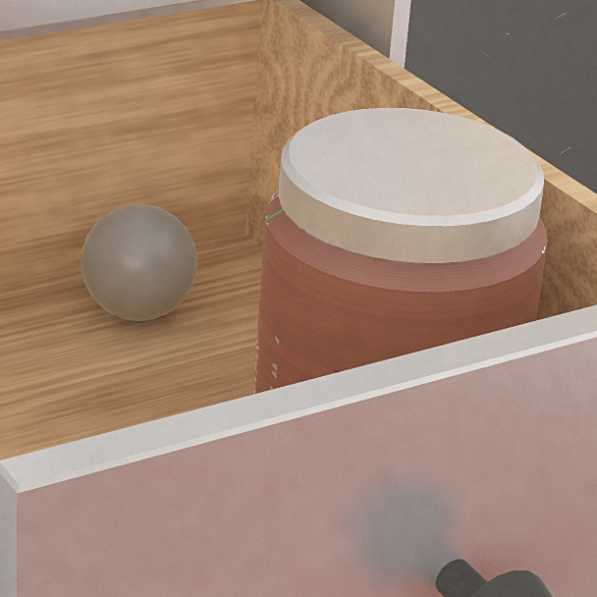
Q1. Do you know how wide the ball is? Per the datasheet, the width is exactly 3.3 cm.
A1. 3.3 cm

